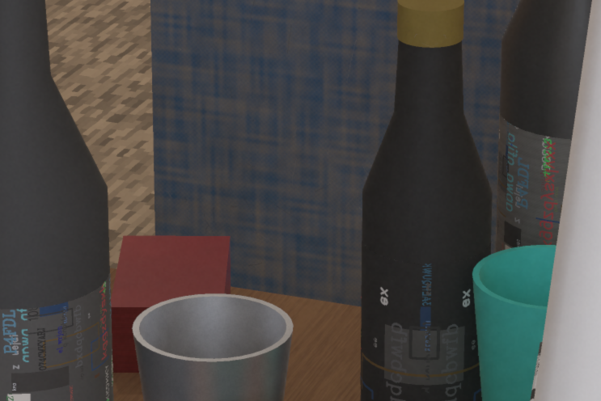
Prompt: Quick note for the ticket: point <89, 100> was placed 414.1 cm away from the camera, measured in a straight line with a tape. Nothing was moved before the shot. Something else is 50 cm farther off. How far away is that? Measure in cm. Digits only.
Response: 464.1

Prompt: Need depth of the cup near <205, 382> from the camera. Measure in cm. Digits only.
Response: 122

